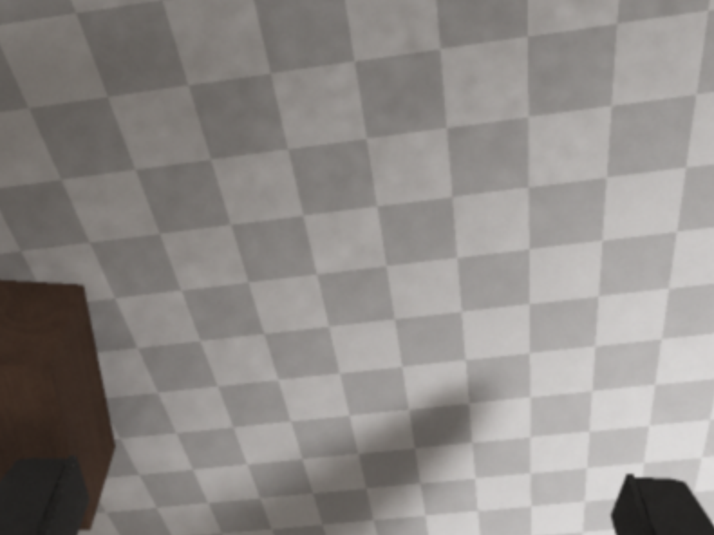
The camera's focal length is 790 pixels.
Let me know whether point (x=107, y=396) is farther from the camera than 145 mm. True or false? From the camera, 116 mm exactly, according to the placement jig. False.
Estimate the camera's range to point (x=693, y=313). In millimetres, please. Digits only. 106
